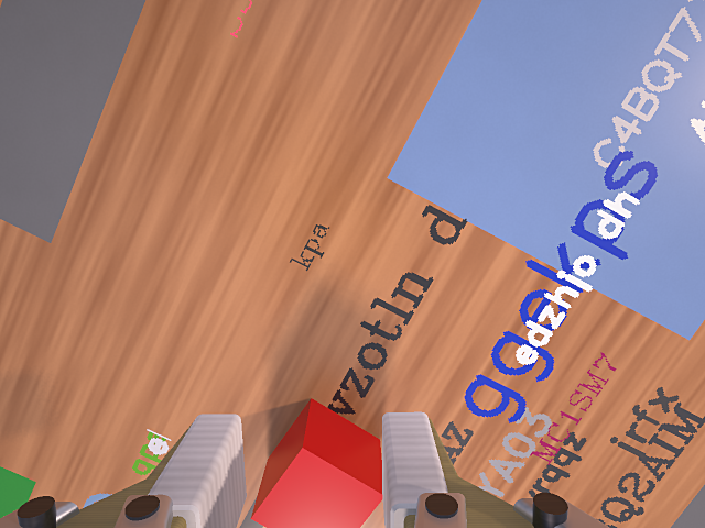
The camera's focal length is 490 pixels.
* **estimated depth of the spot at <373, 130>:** 16.7 cm
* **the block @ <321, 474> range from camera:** 16 cm
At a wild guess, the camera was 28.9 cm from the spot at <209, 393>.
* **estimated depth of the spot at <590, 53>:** 16.1 cm
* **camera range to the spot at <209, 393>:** 18.9 cm
